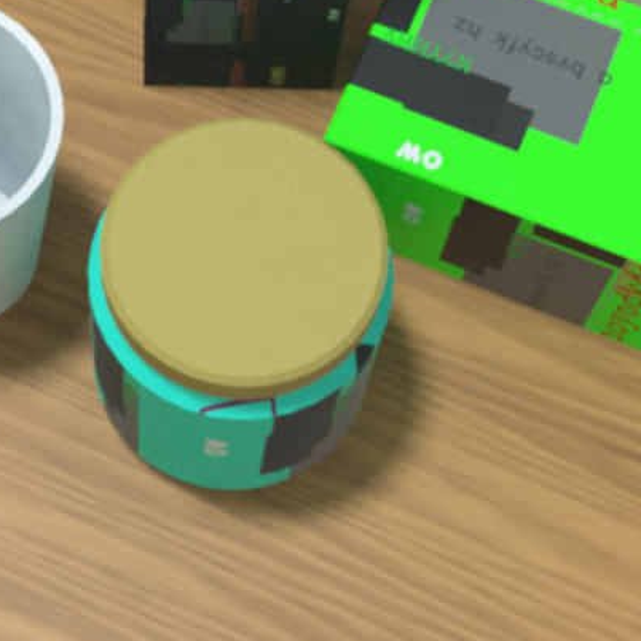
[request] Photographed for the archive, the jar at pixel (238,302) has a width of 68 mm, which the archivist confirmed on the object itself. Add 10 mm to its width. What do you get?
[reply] It works out to 78 mm.
